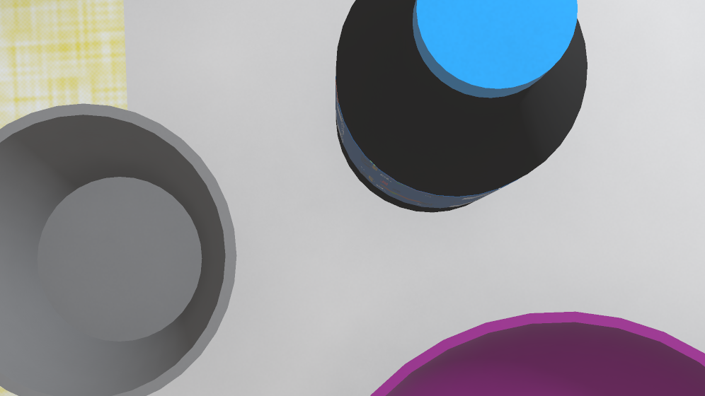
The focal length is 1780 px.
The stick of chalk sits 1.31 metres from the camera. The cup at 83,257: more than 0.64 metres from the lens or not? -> No
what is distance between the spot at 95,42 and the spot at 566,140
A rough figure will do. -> roughly 0.15 metres
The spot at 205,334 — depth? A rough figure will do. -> About 0.47 metres from the camera.
